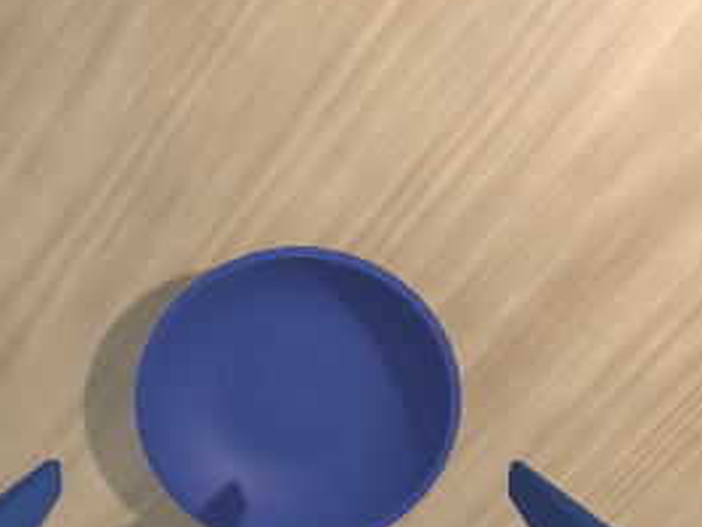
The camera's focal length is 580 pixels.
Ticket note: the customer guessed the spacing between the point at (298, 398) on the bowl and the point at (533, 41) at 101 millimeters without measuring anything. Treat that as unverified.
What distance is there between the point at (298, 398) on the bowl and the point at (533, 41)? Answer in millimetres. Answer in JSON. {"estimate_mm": 129}
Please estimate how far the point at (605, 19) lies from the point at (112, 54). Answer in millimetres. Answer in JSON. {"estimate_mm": 144}
